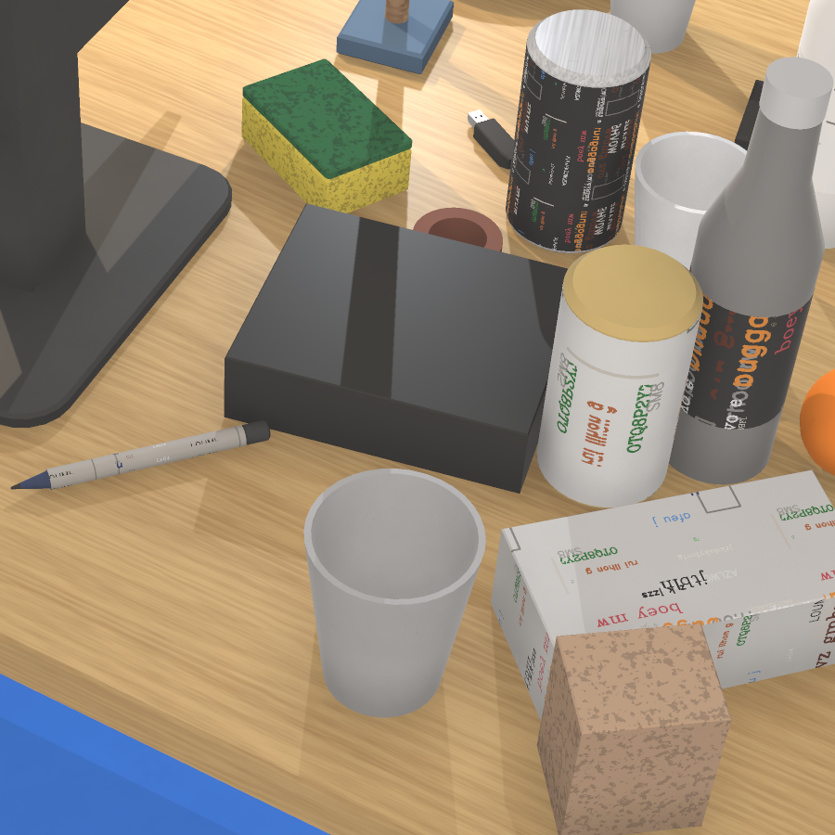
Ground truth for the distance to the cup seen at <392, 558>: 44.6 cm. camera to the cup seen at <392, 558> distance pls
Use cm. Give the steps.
Distance from the camera = 44.6 cm (as stated)
So the depth is 44.6 cm.
